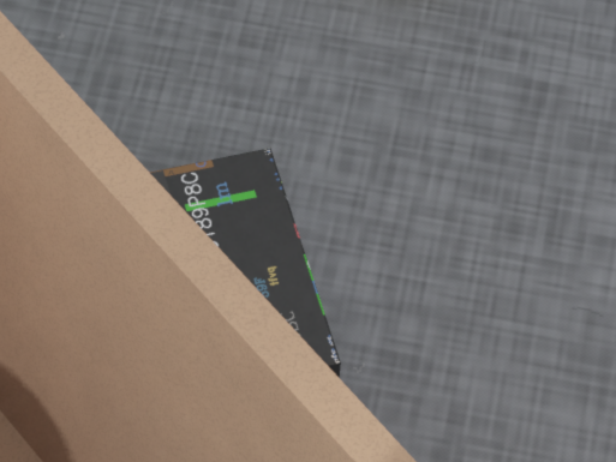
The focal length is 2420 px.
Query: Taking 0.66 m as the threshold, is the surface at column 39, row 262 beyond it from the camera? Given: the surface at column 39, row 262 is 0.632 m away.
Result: no
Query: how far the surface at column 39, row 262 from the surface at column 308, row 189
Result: ~0.185 m
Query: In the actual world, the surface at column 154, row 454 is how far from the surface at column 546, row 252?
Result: ~0.2 m
